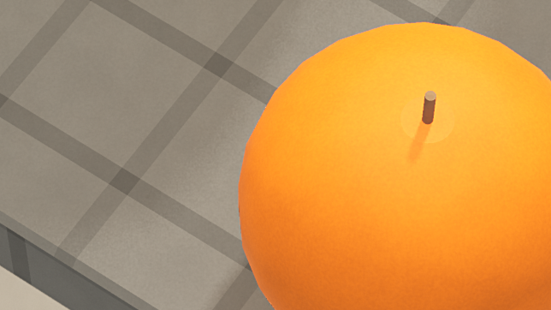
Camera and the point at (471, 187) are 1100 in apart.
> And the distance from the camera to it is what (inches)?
I think there's been a mix-up: it looks like 23 in, not 1100 in.
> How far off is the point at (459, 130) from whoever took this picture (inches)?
23 in
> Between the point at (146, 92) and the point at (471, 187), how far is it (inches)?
5 in
